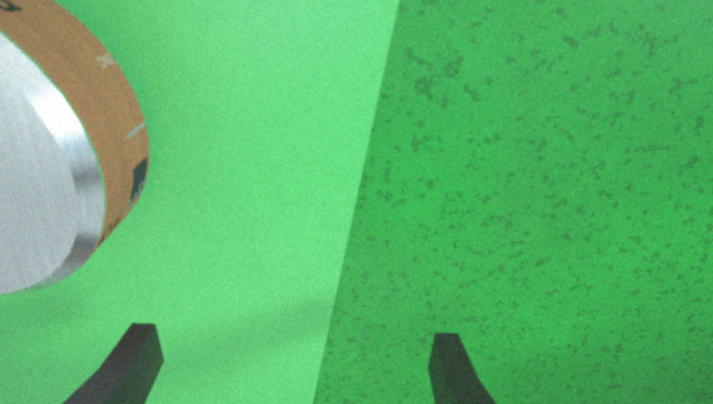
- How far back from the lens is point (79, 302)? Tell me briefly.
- Looks like 16.2 cm.
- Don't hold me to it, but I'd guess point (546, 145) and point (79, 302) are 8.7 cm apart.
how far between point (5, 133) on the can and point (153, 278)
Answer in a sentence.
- The distance is about 7.9 cm.
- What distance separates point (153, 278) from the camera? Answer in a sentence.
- It's 15.6 cm away.
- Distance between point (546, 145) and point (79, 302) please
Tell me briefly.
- Around 17.7 cm.
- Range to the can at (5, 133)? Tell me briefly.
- Close to 9 cm.
